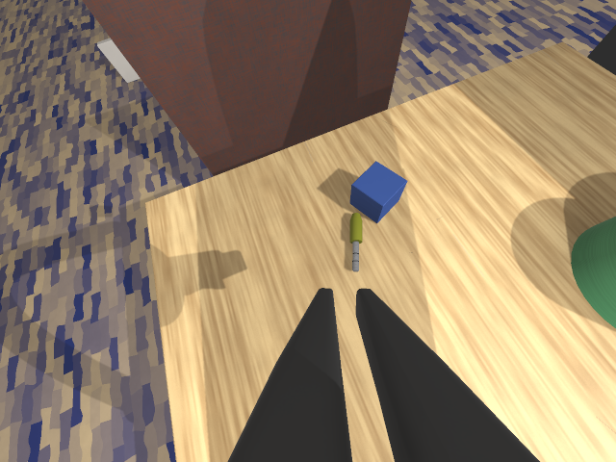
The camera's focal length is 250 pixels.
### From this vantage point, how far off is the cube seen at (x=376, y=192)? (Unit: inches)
9 in from the camera.

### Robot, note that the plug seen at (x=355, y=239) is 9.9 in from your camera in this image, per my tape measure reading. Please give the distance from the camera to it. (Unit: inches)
That's 9.9 in.

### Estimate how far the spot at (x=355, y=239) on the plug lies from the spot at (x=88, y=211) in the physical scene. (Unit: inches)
It comes to 63.9 in.

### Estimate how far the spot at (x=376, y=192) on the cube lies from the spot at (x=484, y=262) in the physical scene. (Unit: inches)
I get 5 in.

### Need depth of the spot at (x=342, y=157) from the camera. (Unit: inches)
The camera is 12.3 in from the spot at (x=342, y=157).

